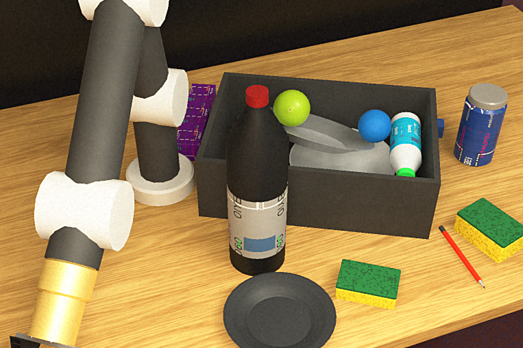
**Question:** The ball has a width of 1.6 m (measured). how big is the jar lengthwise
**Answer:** 0.15 m

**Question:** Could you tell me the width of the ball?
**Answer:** I think there's been a mix-up: it looks like 0.05 m, not 1.6 m.

